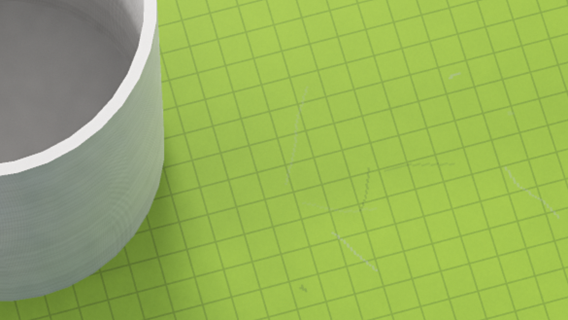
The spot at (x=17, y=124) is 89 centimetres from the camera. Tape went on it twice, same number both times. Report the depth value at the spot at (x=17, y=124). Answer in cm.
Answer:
89 centimeters.
